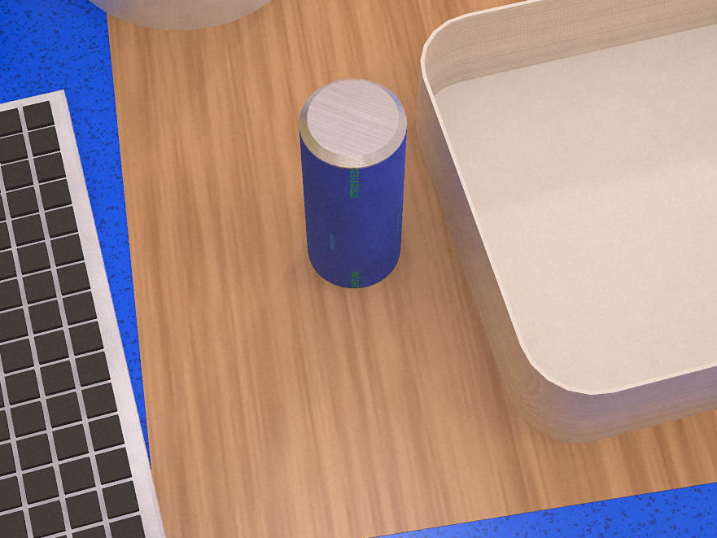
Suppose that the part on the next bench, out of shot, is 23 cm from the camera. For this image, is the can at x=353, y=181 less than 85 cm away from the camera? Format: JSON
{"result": true}
